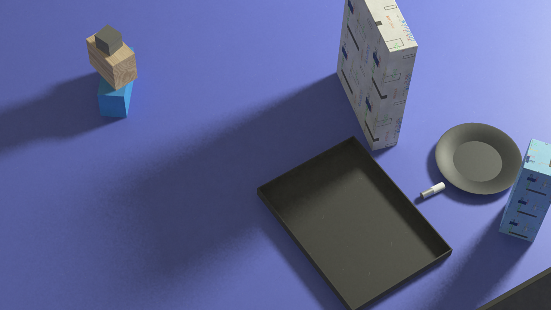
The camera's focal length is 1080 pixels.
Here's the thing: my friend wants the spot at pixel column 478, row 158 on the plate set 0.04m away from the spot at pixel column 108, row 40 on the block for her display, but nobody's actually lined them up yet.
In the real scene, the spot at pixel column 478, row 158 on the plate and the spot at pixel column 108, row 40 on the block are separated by 0.75m, point to point.
